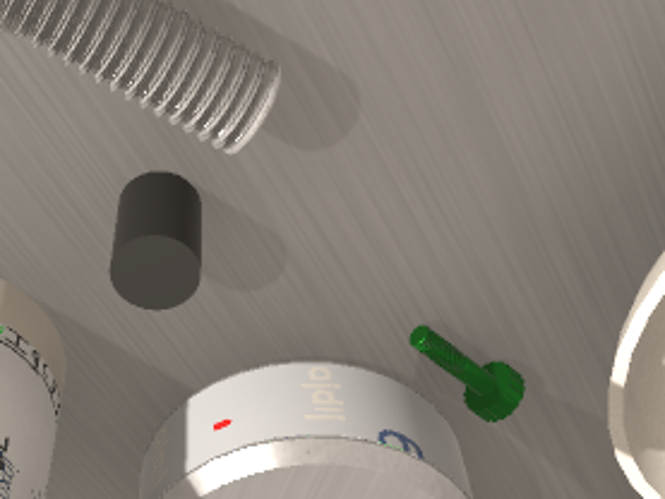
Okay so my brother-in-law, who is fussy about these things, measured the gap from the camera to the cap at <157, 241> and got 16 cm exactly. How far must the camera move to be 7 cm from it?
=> It works out to 9 cm.
